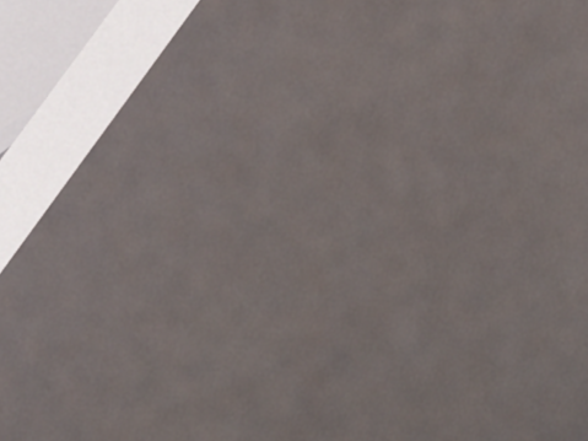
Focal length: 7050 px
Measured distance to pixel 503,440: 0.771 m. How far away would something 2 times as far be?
1.542 m.

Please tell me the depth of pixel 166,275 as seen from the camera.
0.677 m.

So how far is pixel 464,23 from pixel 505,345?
0.051 m.

